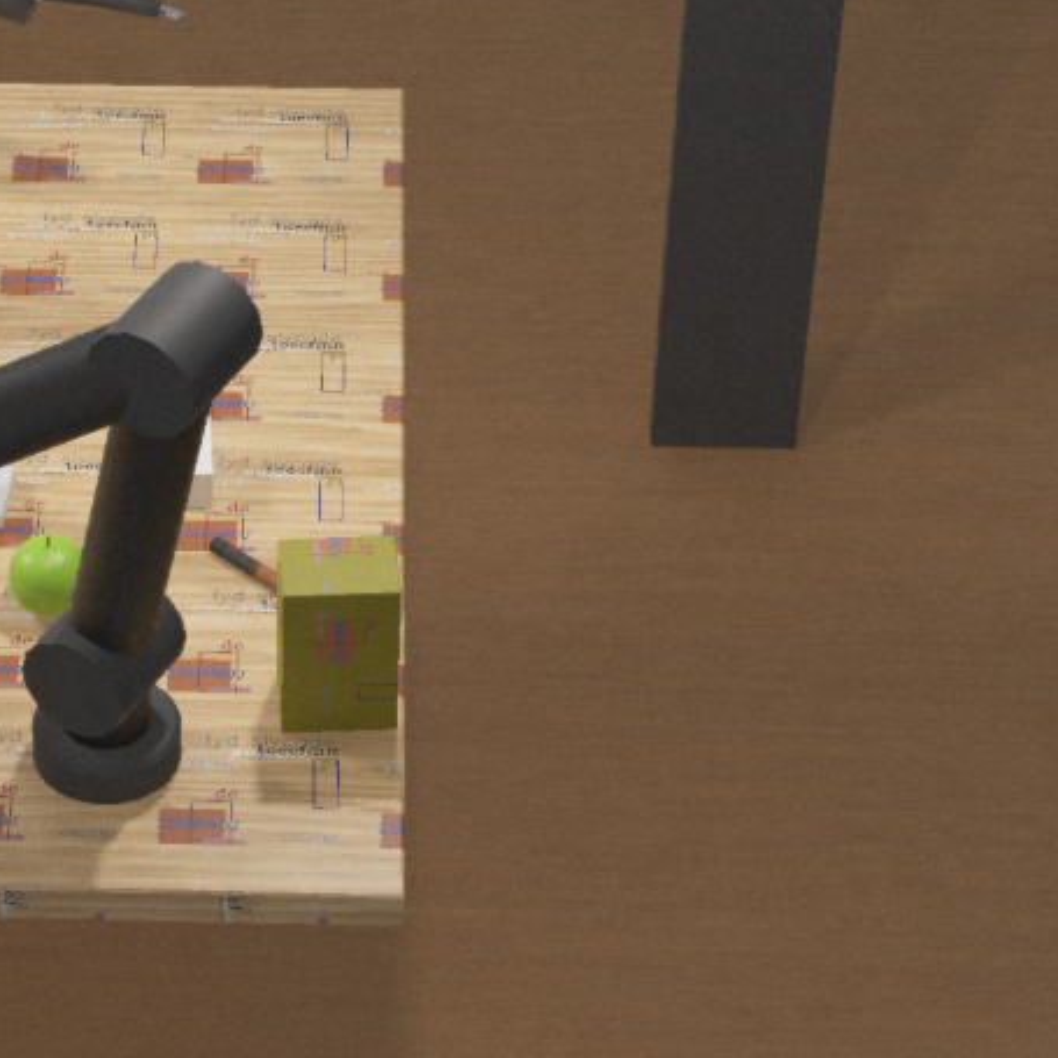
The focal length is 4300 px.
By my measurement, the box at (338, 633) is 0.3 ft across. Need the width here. 0.3 ft
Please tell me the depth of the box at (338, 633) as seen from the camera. approx. 10.6 ft
